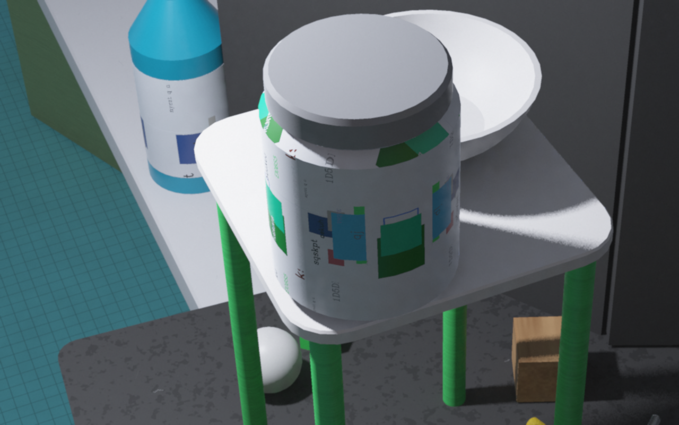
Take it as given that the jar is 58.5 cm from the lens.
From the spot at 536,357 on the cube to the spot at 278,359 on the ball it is 15.2 cm.
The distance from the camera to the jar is 58.5 cm.
